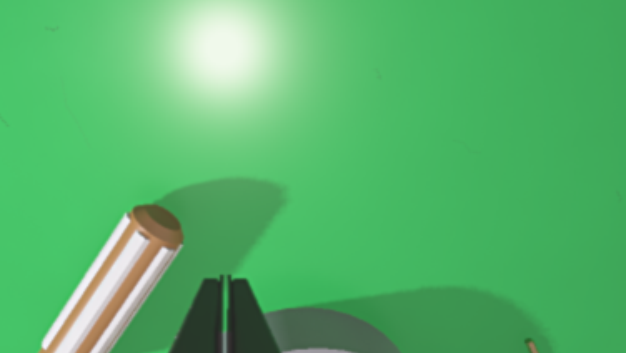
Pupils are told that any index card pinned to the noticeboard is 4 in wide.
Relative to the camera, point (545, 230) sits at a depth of 9 in.
